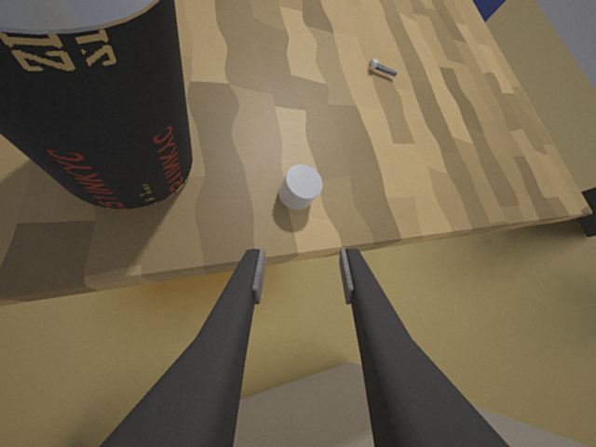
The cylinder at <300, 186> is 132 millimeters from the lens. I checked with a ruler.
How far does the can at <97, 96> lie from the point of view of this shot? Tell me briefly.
The camera is 59 millimeters from the can at <97, 96>.

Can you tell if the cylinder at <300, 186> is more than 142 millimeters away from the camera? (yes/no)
no

